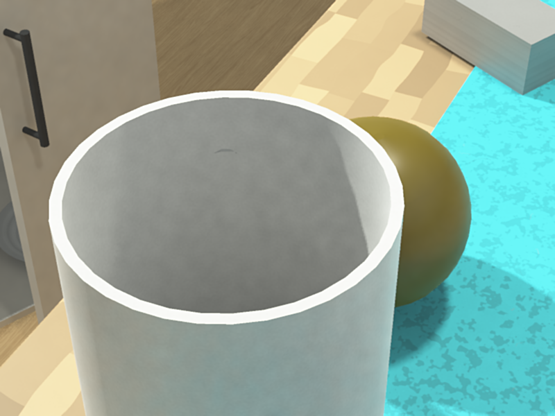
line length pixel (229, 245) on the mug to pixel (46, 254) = 1137 millimetres
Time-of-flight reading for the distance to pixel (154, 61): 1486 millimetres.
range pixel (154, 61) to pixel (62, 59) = 194 millimetres
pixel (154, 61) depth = 1486 millimetres
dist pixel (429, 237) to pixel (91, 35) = 1055 millimetres
